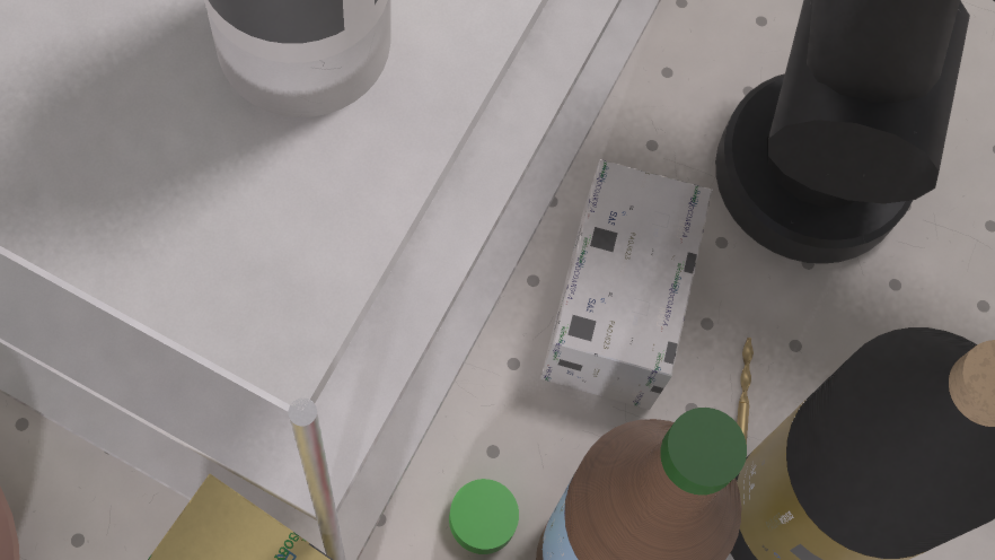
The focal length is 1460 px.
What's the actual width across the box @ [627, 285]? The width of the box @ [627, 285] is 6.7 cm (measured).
6.7 cm, going by the figure you gave.

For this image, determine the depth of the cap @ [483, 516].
81.2 cm from the camera.

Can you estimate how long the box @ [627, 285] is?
It's 13.2 cm long.

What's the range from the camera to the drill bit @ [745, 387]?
Depth: 85.9 cm.

